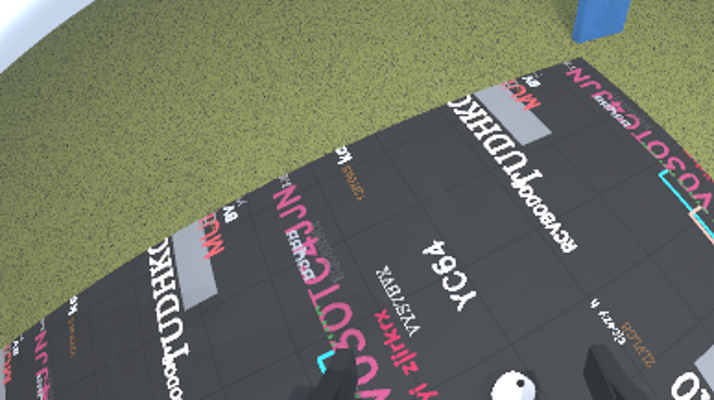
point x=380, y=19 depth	162.3 centimeters
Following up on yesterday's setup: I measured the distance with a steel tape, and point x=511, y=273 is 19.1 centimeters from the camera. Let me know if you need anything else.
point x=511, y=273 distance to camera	19.1 centimeters
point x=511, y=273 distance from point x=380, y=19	163.5 centimeters
